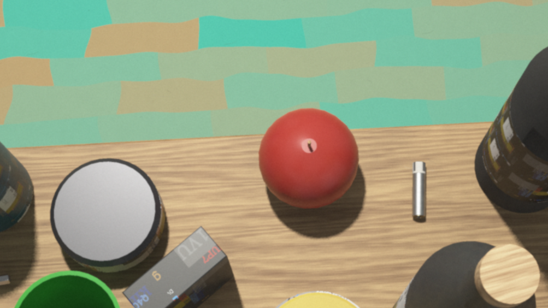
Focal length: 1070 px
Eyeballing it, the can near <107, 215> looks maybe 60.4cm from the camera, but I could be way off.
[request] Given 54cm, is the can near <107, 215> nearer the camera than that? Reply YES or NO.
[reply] NO
